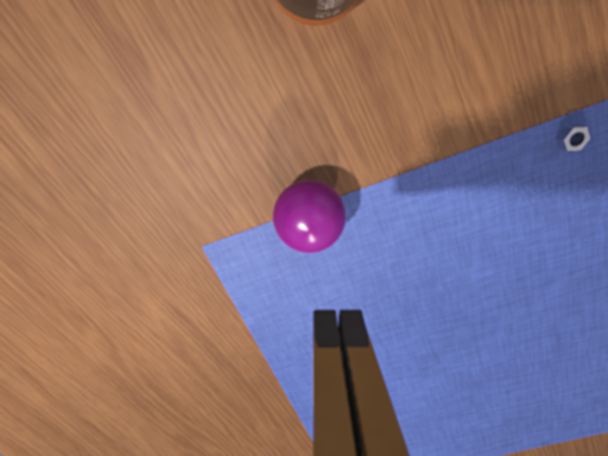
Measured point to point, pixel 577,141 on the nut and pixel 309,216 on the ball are 16.5 cm apart.
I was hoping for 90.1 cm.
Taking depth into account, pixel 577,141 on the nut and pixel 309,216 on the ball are 16.5 cm apart.
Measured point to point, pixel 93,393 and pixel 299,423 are 18.2 cm apart.
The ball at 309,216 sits 16.4 cm from the camera.
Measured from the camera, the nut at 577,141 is 18.5 cm away.
